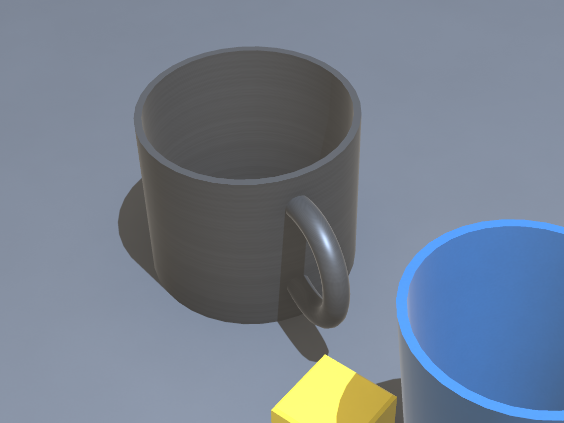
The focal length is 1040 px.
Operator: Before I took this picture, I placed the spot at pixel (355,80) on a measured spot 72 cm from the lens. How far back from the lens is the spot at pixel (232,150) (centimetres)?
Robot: 62 cm.
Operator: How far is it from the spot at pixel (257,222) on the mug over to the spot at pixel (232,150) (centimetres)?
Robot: 12.1 cm.
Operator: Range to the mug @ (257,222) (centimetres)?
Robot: 50.7 cm.
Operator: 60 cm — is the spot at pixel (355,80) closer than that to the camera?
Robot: No.
